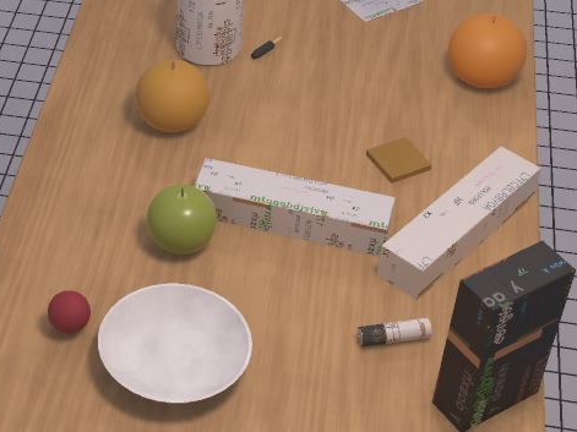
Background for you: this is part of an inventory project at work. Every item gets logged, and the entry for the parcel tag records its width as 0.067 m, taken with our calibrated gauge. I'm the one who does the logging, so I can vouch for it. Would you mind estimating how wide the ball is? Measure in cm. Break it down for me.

Distance from the camera ≈ 126.6 cm
Edges: (48, 312), (90, 312)
Size in the image = 90 - 48 = 42 px
Focal length ≈ 1390 px
True size = distance from the camera * size in the image / focal length = 126.6 * 42 / 1390 = 3.8 cm
